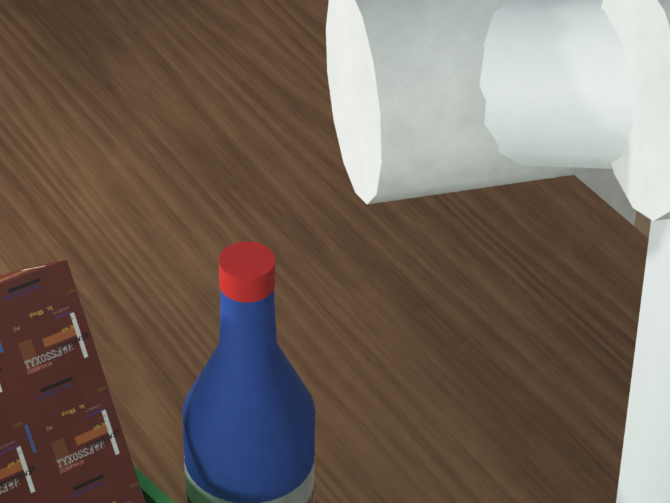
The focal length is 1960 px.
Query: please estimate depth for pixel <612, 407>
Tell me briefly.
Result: Depth: 138.7 cm.
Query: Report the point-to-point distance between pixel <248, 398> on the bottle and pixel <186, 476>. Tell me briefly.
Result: 8.8 cm or so.
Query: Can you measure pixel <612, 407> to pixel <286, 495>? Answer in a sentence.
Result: It comes to 35 cm.
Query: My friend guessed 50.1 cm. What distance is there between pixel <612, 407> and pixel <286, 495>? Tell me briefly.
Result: ~35 cm
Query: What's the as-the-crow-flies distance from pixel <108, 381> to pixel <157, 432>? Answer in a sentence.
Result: It's about 6.2 cm.
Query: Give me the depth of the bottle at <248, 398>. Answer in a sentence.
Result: I'd say 107.9 cm.
